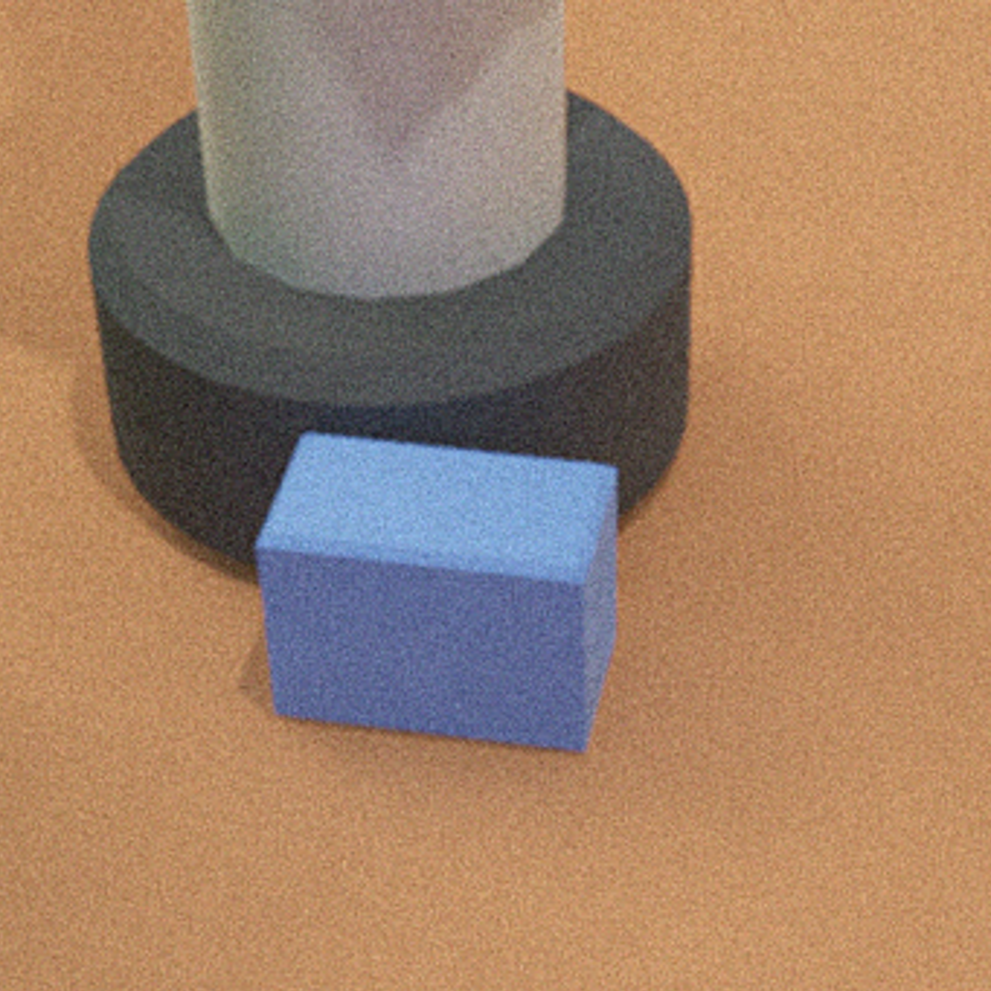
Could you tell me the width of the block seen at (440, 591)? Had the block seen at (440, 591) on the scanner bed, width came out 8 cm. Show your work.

Physical size = 8.0 cm (given)
So the width is 8.0 cm.
